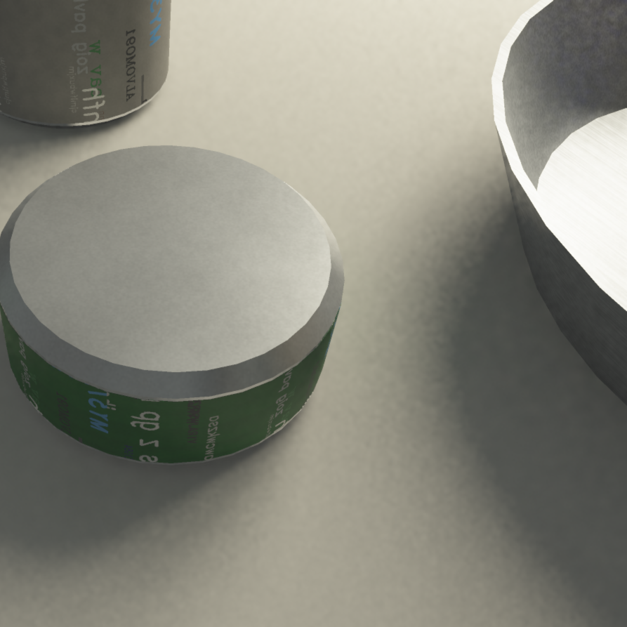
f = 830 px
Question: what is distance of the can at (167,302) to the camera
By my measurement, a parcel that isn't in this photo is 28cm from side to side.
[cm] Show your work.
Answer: Real size: about 8.0 cm
Endpoints: (2, 318), (342, 290)
Size in pixels = sqrt((342 - 2)^2 + (318 - 290)^2) = 341 px
Distance from the camera = focal length * real size / size in pixels = 830 * 8.0 / 341 = 19.5 cm
